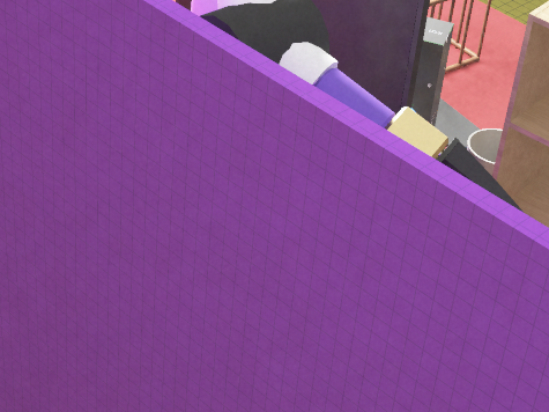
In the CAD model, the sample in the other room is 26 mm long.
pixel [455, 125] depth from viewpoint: 2053 mm
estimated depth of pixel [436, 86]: 1880 mm
